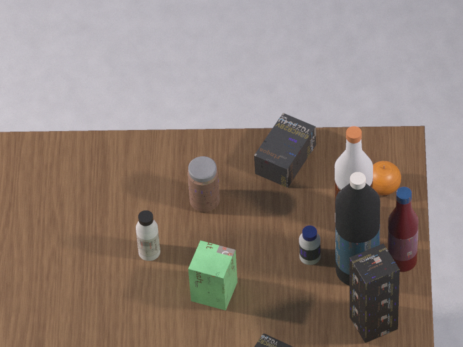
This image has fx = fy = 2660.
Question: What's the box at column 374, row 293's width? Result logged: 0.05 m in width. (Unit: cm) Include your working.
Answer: Physical span = 5.0 cm (given)
There's nothing to calculate: the width is 5.0 cm.
